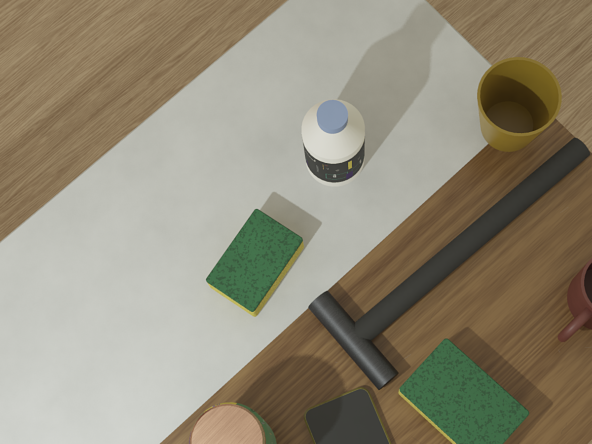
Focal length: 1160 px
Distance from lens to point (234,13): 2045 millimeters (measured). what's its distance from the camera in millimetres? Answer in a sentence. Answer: Point (234,13) sits 2045 millimeters from the camera.
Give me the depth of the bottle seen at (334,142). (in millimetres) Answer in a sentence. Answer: The depth of the bottle seen at (334,142) is 1121 millimeters.
